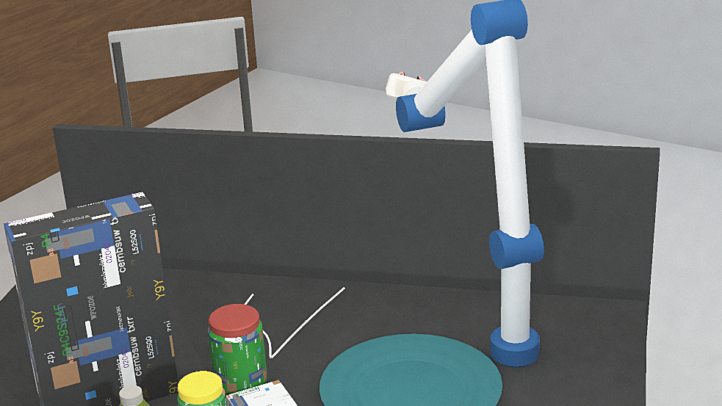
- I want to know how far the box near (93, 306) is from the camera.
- ~1.65 m
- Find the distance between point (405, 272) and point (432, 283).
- ~0.05 m
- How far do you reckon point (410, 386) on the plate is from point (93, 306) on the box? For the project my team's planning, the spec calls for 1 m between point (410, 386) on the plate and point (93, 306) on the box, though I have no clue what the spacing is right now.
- ~0.47 m
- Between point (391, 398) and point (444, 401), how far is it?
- ~0.08 m
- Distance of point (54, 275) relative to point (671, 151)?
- ~3.52 m
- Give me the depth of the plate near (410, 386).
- ~1.74 m
